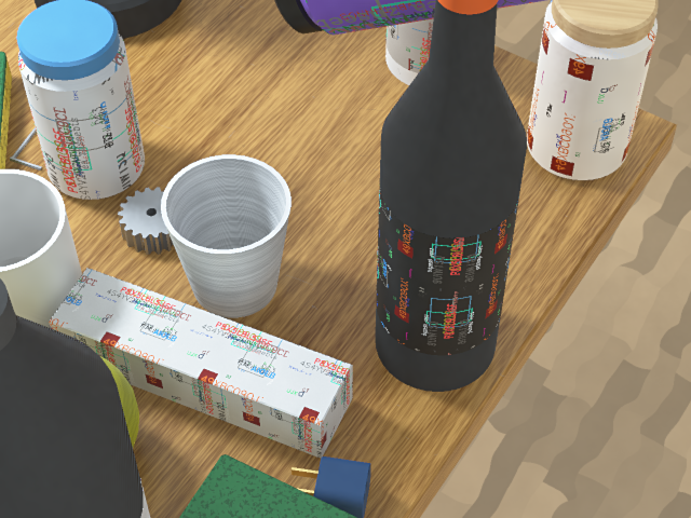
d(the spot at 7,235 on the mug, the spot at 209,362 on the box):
6.8 inches
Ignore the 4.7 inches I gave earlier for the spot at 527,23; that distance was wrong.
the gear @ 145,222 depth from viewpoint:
34.5 inches
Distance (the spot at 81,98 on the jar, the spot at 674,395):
50.3 inches
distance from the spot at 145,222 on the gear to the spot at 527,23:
63.8 inches
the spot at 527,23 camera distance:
93.8 inches
